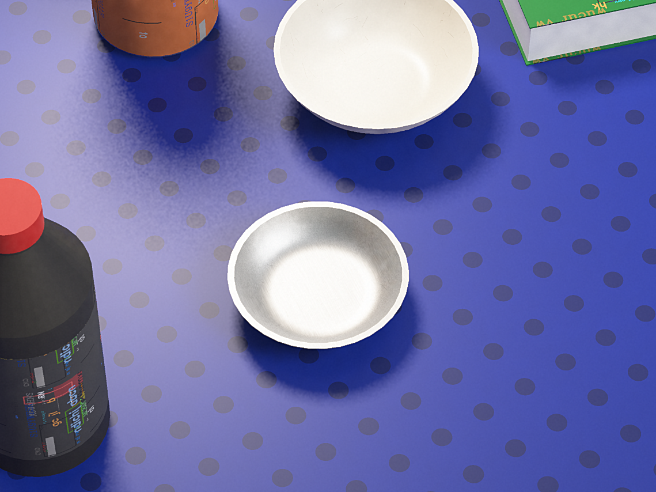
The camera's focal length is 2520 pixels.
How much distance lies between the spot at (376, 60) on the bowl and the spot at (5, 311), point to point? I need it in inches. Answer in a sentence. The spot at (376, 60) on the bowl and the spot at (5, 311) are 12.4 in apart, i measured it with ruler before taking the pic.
It comes to 12.4 in.
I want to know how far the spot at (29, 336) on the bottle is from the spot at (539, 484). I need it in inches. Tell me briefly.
9.9 in
